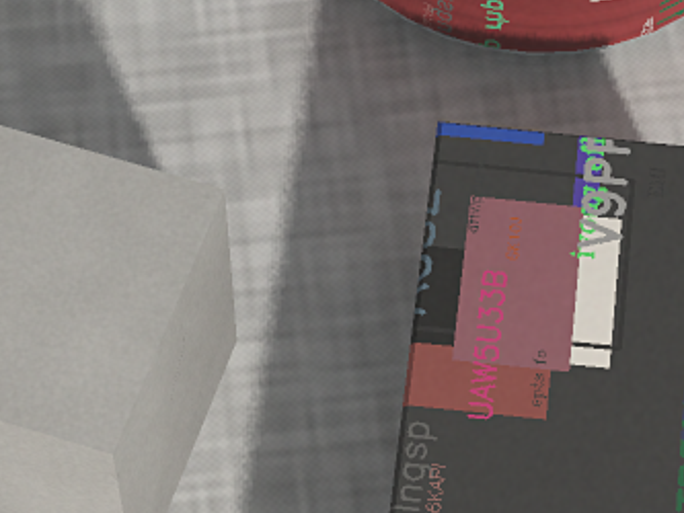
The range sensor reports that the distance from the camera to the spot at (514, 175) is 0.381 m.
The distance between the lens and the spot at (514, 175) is 0.381 m.
